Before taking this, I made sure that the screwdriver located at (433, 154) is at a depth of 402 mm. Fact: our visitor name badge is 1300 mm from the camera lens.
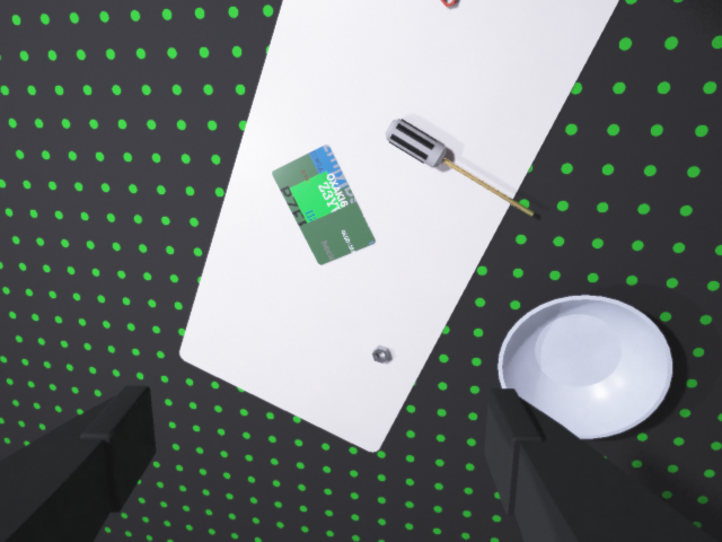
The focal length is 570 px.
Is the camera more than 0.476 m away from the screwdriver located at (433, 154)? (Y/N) N.
